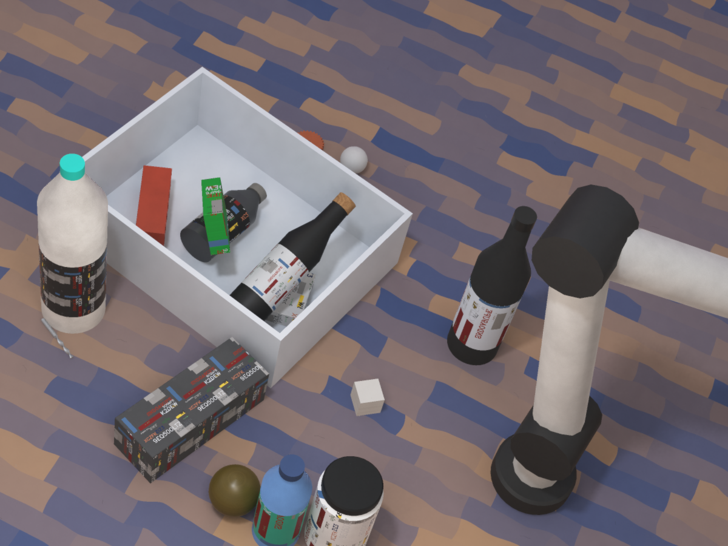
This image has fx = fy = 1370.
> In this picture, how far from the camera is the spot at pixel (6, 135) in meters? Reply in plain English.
Its depth is about 2.1 metres.
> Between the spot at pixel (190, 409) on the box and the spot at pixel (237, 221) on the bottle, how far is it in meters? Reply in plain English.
Just about 0.3 metres.
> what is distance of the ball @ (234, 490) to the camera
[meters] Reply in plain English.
Around 1.7 metres.
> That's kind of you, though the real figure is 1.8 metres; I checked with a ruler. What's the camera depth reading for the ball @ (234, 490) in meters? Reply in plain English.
It's 1.8 metres, as stated.
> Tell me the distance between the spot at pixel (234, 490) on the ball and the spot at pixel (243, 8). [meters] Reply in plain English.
I get 1 metre.
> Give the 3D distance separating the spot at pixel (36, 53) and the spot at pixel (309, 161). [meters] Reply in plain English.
It comes to 0.5 metres.
